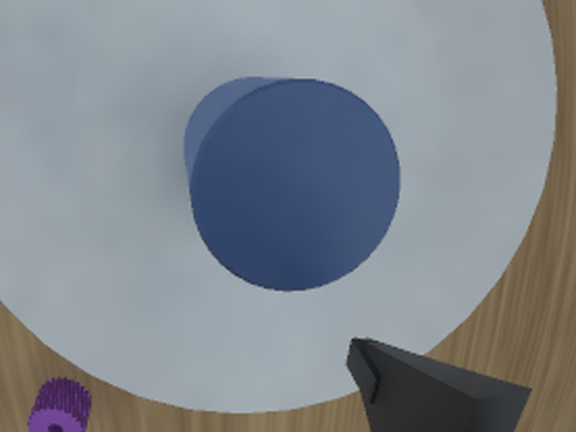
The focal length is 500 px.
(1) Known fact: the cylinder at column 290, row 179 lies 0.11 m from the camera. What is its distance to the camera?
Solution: 0.11 m.
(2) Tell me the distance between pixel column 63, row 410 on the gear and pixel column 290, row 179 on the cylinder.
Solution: Roughly 0.136 m.
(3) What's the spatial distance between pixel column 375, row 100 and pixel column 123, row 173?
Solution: Roughly 0.097 m.
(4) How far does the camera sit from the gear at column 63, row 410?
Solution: Roughly 0.171 m.
